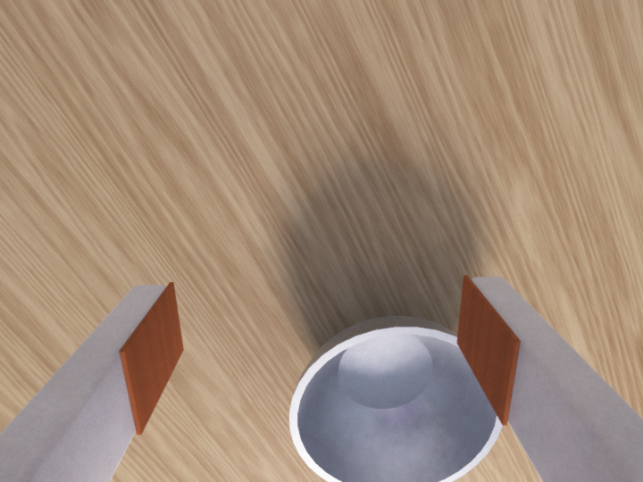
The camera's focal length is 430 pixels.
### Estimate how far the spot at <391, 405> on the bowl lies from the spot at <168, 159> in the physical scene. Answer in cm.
Approximately 14.2 centimeters.

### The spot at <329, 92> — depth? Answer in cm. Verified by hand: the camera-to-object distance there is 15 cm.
15 centimeters.

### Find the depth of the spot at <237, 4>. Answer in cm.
Approximately 14 centimeters.

